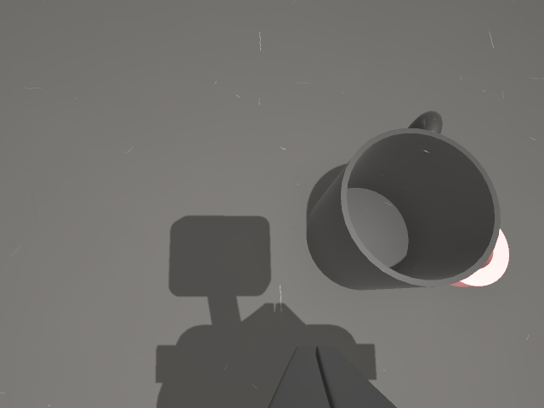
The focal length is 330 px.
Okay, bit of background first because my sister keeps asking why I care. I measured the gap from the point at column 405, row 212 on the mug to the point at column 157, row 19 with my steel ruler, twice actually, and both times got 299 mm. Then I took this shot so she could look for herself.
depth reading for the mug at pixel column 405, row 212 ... 283 mm
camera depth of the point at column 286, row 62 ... 329 mm
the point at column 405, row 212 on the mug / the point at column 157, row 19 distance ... 299 mm
